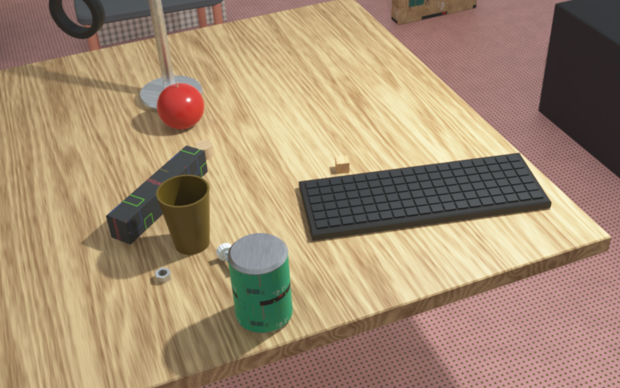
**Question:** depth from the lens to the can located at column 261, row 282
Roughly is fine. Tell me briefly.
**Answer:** It's 37 inches away.

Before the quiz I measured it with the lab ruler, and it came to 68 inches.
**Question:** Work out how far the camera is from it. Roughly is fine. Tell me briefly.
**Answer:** According to the information above, 68 inches.

